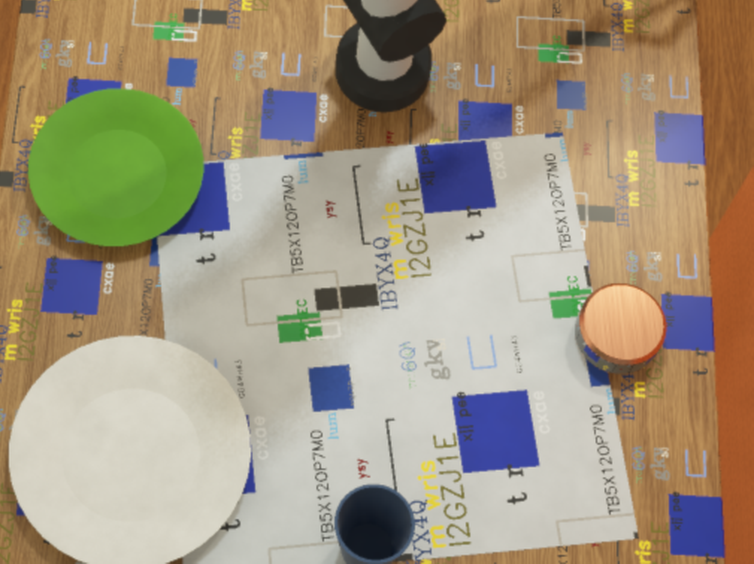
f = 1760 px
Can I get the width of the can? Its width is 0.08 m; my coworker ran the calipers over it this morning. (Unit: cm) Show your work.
Real size = 8.0 cm (from the question)
So the width is 8.0 cm.
